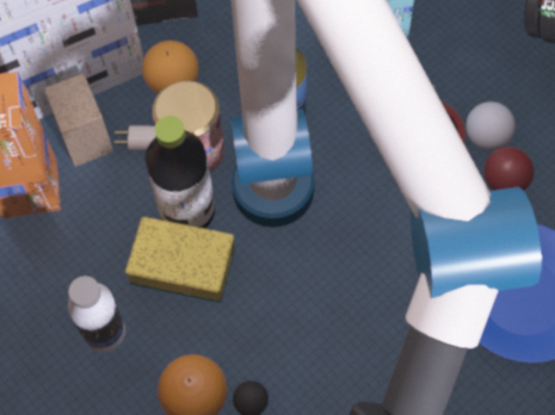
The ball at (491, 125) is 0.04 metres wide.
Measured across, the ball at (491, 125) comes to 0.04 metres.
